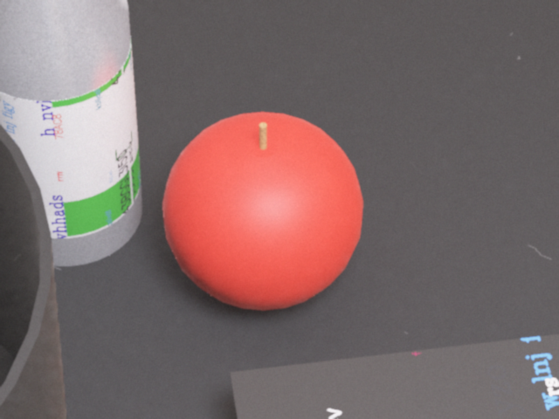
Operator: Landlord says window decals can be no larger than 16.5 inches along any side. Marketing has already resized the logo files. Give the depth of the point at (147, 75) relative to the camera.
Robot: 28.7 inches
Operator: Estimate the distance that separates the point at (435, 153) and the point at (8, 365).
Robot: 7.1 inches
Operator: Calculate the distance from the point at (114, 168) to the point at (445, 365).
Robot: 5.2 inches
